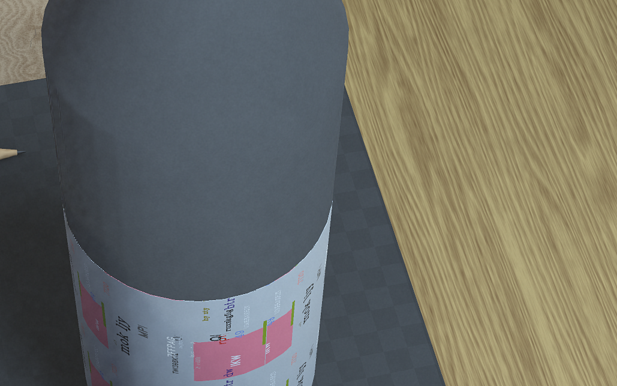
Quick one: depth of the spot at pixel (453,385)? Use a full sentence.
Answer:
Along the camera's viewing axis, the spot at pixel (453,385) is 1461 mm out.
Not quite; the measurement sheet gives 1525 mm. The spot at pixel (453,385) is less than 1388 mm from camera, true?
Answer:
no
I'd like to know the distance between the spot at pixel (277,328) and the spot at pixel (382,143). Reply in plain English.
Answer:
Straight-line distance, the spot at pixel (277,328) to the spot at pixel (382,143): 1126 mm.
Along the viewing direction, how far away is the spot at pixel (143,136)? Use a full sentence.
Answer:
The camera sees the spot at pixel (143,136) at a depth of 463 mm.
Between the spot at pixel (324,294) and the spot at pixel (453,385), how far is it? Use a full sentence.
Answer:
The straight-line distance between the spot at pixel (453,385) and the spot at pixel (324,294) is 823 mm.
